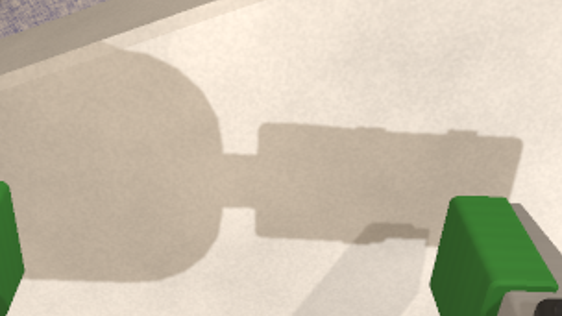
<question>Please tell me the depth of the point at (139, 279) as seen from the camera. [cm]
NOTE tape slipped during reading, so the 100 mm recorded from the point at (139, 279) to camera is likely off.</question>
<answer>12.7 centimetres</answer>
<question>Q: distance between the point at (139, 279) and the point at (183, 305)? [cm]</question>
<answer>1.1 centimetres</answer>
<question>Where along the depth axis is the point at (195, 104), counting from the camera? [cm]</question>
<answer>10.7 centimetres</answer>
